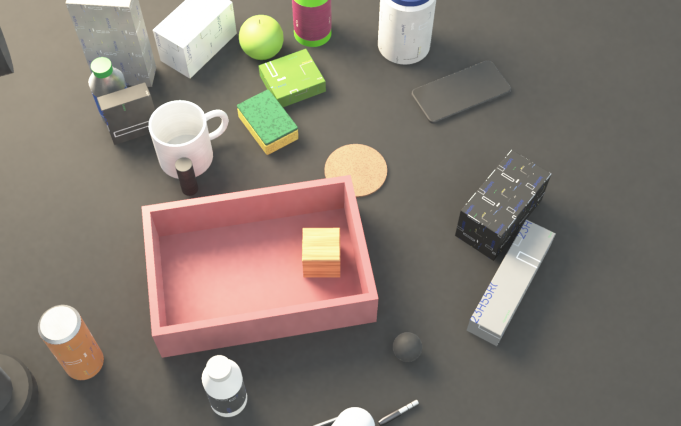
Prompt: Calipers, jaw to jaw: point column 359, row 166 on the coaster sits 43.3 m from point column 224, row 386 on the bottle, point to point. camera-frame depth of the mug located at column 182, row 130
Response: 140.4 centimeters

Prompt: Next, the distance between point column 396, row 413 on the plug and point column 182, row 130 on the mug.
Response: 55.5 centimeters

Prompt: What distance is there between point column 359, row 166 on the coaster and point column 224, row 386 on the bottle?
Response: That 43.3 m doesn't fit this picture. I'd estimate 43.3 centimeters.

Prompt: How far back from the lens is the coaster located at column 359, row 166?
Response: 138.5 centimeters

